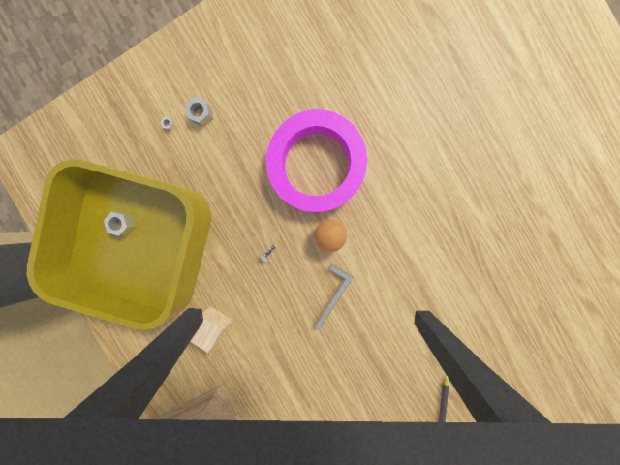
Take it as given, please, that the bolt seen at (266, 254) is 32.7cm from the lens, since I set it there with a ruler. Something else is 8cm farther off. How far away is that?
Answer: 40.7cm
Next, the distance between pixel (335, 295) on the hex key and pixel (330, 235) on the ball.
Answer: about 9cm
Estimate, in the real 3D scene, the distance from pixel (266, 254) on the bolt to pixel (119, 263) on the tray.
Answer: about 21.3cm
